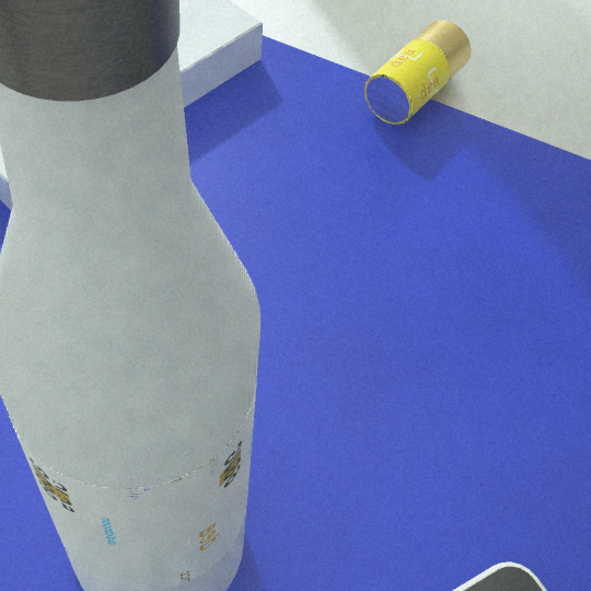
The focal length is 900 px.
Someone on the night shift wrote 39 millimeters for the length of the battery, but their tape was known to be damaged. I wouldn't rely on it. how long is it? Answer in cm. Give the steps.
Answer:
Depth: about 41.6 cm
Edge pixels: (374, 112), (461, 30)
Apparent size = sqrt((461 - 374)^2 + (112 - 30)^2) = 120 px
Actual size = depth * apparent size / focal length = 41.6 * 120 / 900 = 5.5 cm
